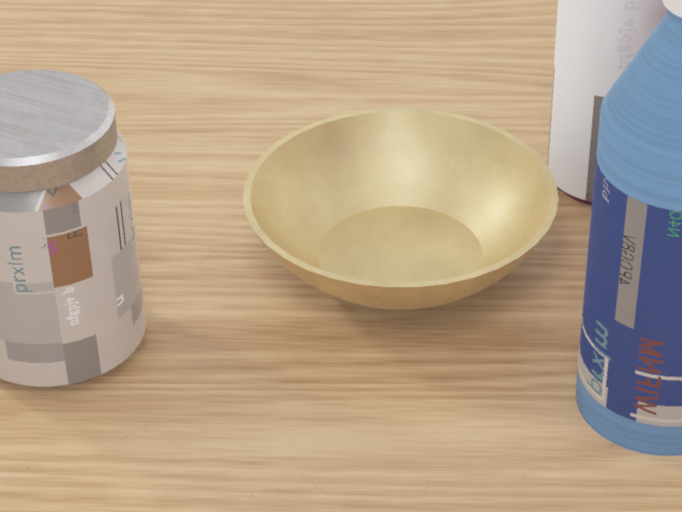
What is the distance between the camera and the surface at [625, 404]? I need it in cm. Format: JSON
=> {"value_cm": 63.1}
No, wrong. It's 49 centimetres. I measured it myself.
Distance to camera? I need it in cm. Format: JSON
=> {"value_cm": 49}
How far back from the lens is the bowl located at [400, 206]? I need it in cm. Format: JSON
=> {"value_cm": 59.4}
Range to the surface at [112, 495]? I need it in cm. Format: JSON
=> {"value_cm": 48.7}
